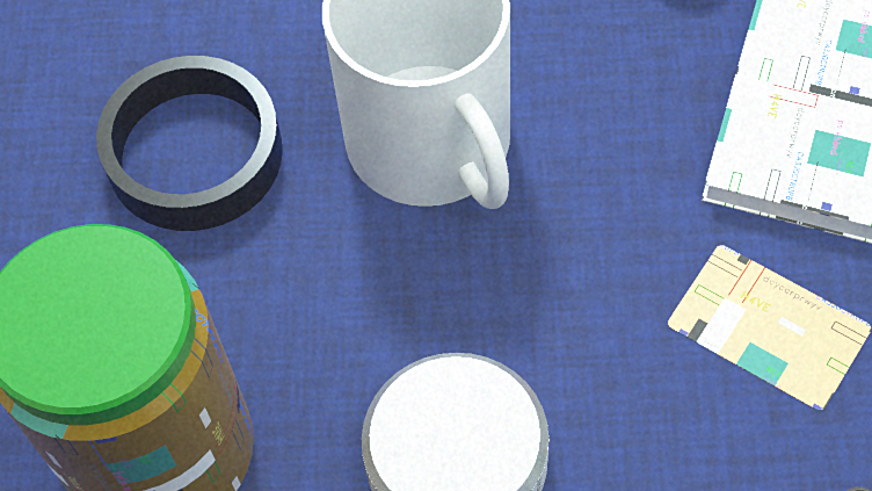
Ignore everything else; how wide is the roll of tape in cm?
9 cm.
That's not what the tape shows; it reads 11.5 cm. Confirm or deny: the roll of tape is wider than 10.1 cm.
Yes.
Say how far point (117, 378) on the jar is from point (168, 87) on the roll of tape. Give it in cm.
34.1 cm.
